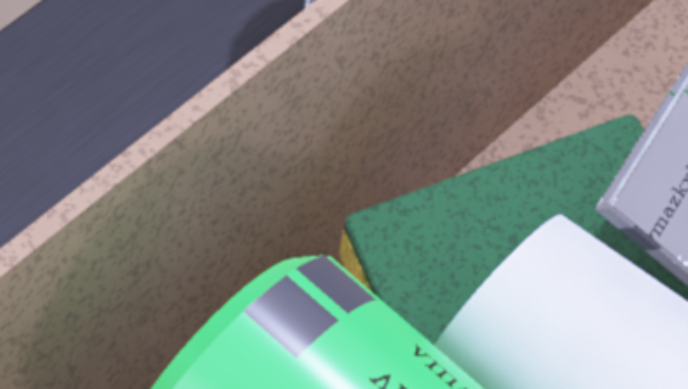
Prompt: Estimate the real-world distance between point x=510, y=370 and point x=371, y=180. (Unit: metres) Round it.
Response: 0.17m

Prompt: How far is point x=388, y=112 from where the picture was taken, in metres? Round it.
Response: 0.84m

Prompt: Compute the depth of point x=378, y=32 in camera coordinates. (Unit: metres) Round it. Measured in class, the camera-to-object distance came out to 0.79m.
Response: 0.79m

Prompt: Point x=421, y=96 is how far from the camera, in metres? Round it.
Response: 0.86m

